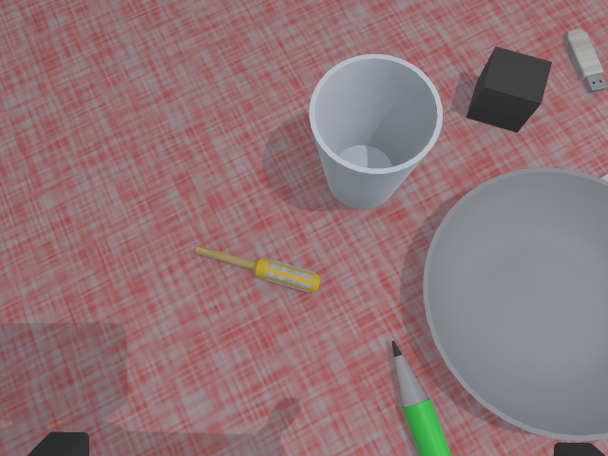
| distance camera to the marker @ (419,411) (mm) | 311 |
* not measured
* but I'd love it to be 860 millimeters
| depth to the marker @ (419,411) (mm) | 311 |
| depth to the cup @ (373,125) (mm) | 352 |
